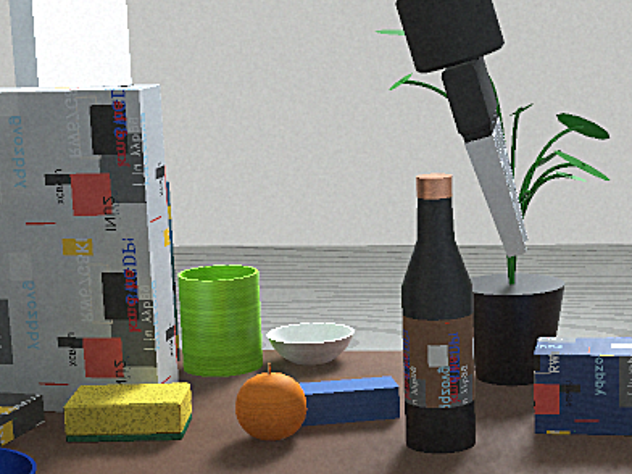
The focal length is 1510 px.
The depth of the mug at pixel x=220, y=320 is 1.53 m.
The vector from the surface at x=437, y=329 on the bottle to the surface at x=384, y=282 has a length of 4.06 m.
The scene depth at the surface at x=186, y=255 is 5.99 m.
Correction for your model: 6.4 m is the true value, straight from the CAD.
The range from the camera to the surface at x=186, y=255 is 6.4 m.
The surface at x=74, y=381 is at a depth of 1.52 m.
